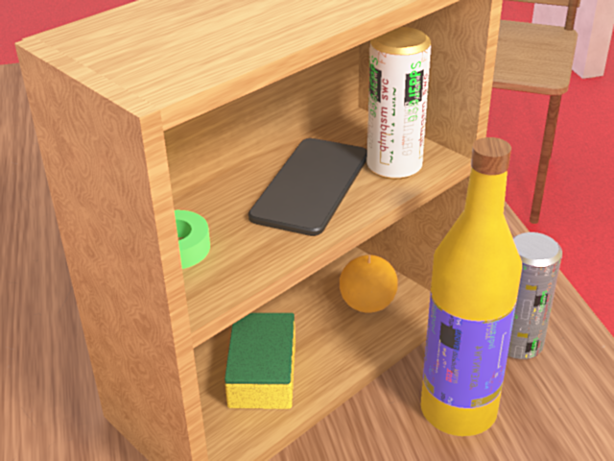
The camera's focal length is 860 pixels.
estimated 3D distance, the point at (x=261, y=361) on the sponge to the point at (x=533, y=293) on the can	27.7 centimeters
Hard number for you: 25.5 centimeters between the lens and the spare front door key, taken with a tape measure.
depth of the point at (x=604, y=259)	244.1 centimeters
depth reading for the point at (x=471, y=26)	76.8 centimeters
